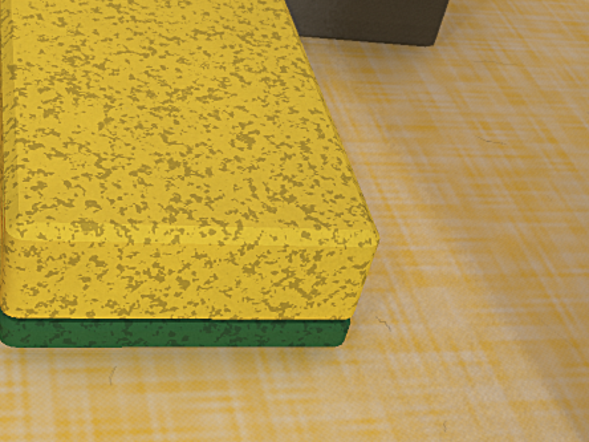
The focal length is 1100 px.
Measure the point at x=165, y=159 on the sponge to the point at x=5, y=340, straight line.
about 40 millimeters

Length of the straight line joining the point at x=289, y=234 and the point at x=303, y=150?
about 23 millimeters

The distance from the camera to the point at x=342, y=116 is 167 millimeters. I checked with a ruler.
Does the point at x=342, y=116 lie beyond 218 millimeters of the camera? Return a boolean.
false

